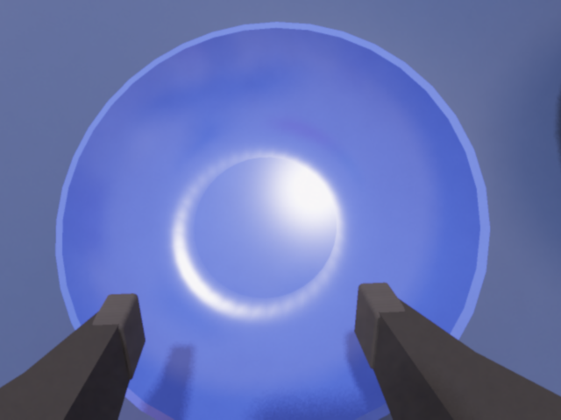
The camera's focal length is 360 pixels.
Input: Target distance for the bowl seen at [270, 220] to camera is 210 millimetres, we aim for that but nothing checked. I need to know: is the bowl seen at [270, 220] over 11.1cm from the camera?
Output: Yes.
